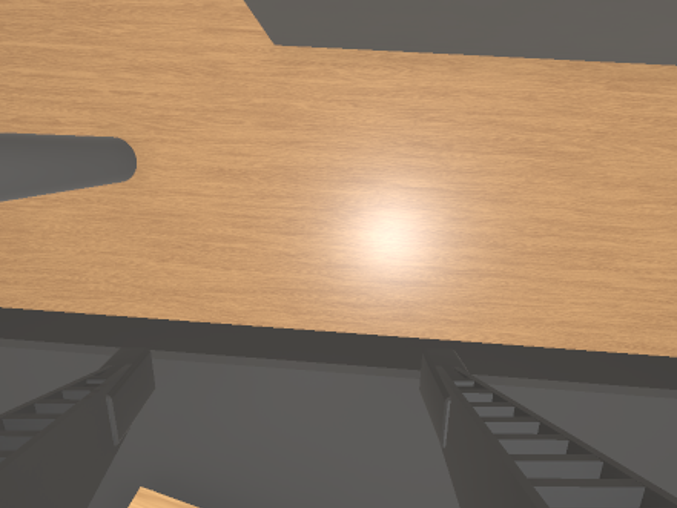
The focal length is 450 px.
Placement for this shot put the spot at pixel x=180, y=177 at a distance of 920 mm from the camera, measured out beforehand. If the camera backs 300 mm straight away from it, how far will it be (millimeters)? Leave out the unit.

1220

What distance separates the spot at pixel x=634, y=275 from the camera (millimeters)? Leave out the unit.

959

